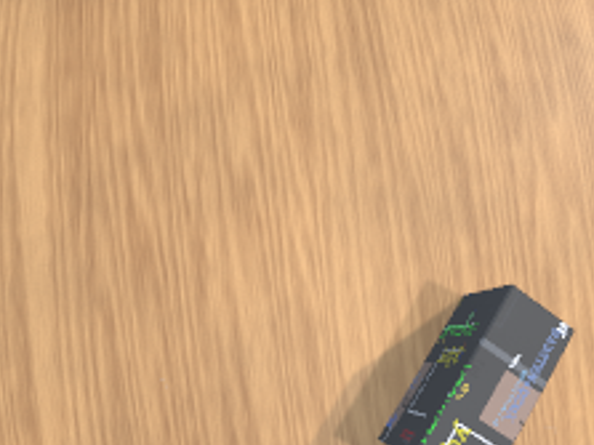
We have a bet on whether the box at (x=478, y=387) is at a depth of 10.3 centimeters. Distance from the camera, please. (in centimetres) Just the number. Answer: 18.9
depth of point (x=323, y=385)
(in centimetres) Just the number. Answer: 22.6
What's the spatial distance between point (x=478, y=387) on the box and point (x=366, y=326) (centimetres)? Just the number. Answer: 5.5
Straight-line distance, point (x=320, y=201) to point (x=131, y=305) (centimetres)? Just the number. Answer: 7.8
